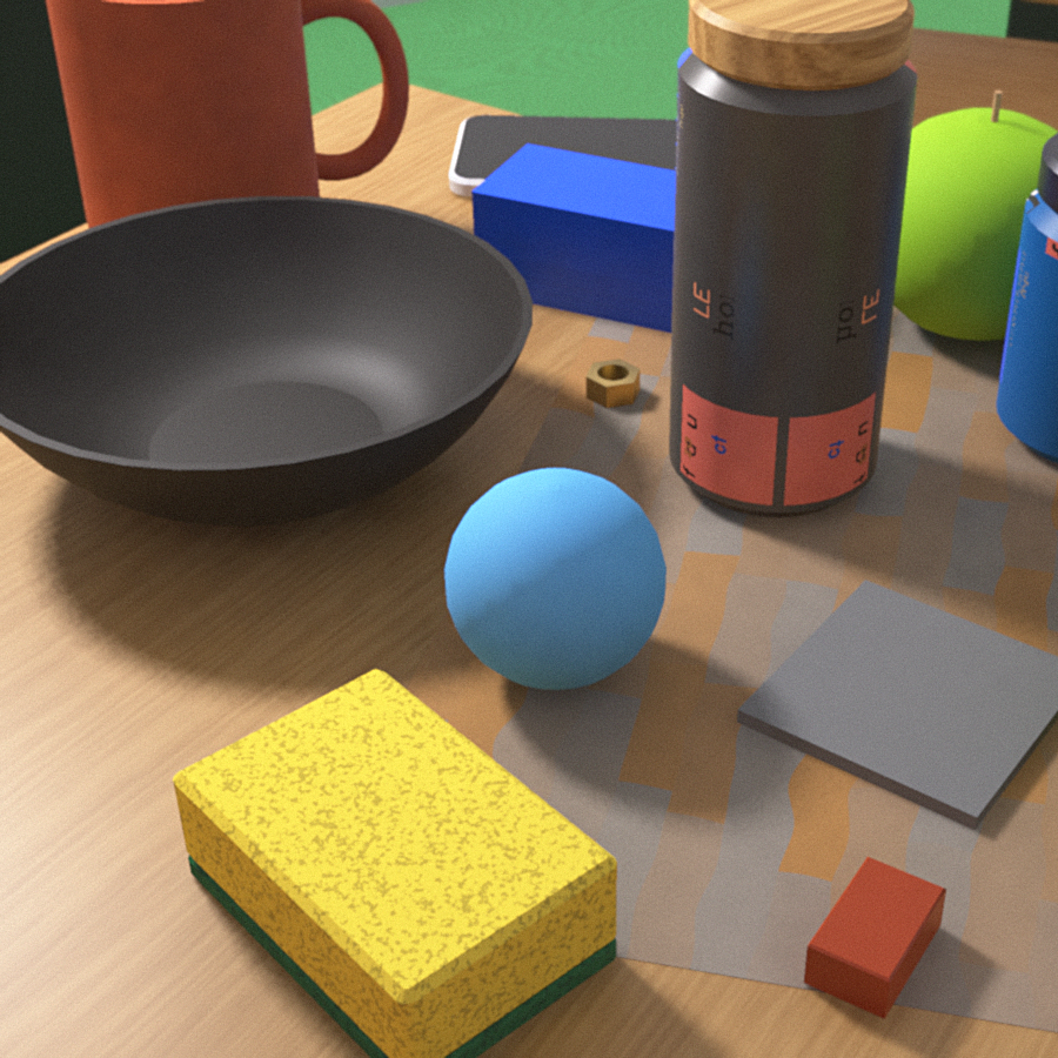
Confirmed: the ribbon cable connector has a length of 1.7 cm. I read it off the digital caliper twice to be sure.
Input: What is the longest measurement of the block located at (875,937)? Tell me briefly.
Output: The overall length of the block located at (875,937) works out to 3.2 cm.
